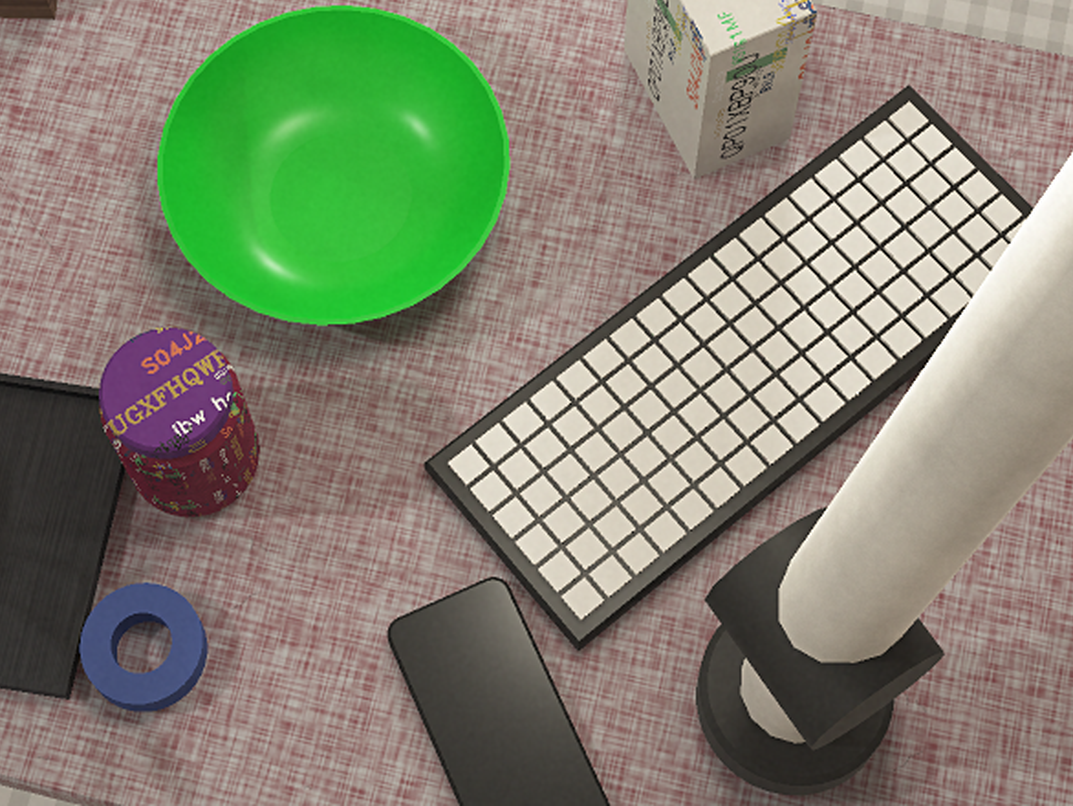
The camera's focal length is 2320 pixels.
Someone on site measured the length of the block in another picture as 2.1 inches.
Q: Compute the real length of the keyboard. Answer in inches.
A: 14 inches
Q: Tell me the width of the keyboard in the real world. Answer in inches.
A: 5.2 inches
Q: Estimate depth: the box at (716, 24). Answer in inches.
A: 47.1 inches
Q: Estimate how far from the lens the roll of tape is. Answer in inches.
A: 47.7 inches
